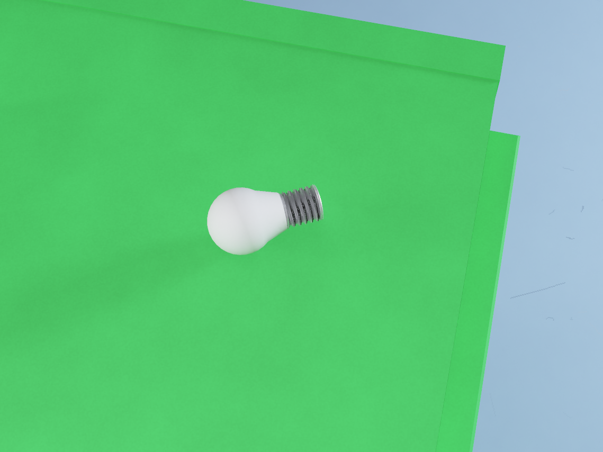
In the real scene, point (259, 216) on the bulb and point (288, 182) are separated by 31 millimetres, point to point.
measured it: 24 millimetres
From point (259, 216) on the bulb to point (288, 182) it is 24 millimetres.
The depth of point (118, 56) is 300 millimetres.
